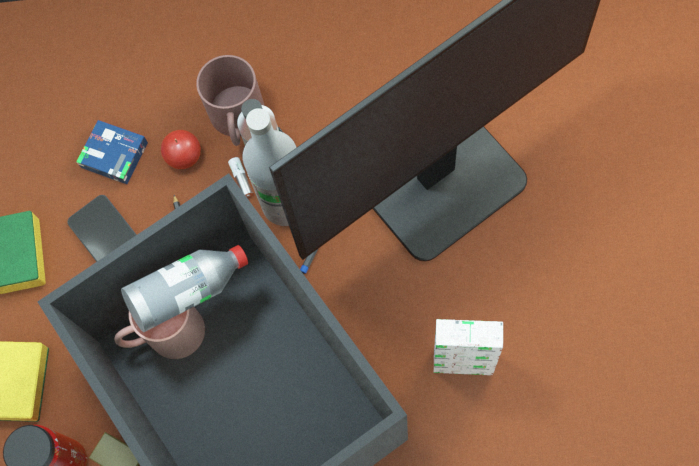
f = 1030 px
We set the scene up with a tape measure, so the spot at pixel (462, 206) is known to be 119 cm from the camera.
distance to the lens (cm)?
119
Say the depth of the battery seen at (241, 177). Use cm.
121
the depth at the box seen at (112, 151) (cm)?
123
